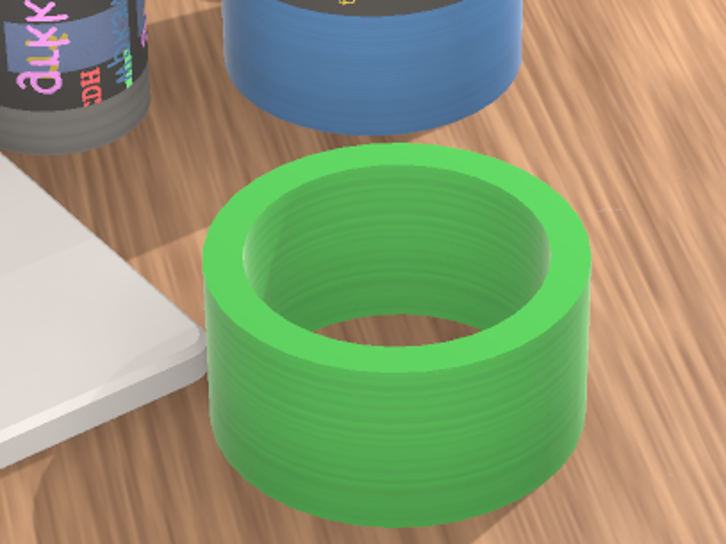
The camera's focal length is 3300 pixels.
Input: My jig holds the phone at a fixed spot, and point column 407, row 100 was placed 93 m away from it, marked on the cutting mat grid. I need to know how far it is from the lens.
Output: I think there's been a mix-up: it looks like 93.3cm, not 93 m.
